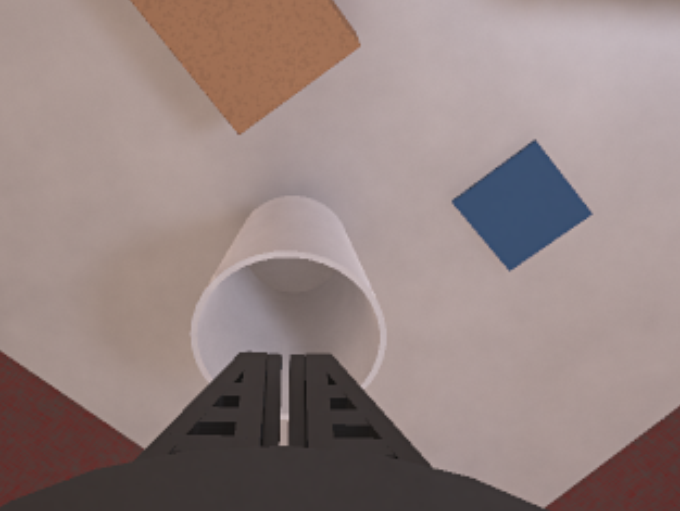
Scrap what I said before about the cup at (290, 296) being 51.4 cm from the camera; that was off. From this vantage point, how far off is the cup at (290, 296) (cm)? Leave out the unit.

44.1

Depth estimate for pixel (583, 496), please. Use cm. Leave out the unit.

163.1

